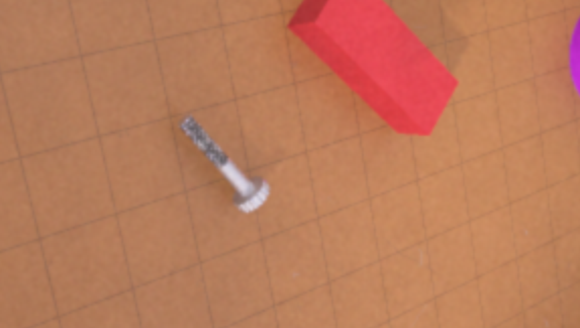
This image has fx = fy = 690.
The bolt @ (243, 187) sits 25.2 cm from the camera.
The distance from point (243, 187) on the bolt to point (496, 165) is 14.7 cm.
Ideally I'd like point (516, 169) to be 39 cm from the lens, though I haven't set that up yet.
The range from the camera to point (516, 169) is 35.5 cm.
